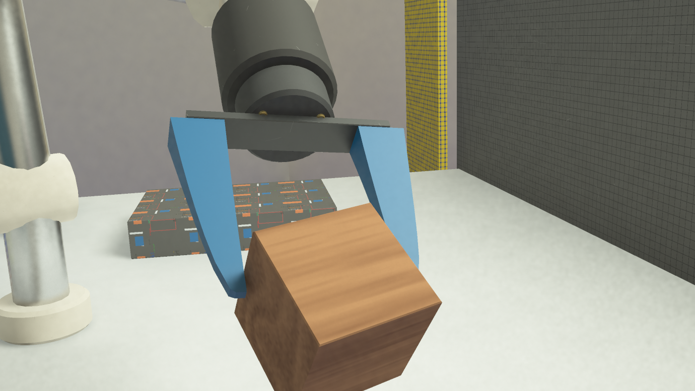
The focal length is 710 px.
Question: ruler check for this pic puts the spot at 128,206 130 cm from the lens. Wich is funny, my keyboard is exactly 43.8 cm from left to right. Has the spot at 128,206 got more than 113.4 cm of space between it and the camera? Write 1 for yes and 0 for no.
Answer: 1

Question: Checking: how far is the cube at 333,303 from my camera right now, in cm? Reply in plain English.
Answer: The z-distance from the camera to the cube at 333,303 is 29.4 cm.

